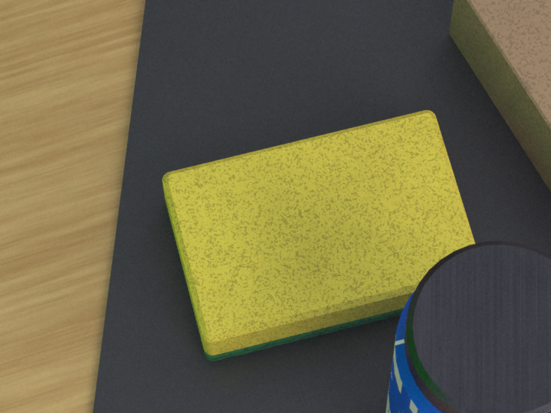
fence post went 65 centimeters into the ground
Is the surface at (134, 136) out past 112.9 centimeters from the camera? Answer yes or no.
no

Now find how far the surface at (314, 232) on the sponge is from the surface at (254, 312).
About 3.6 centimeters, straight-line.

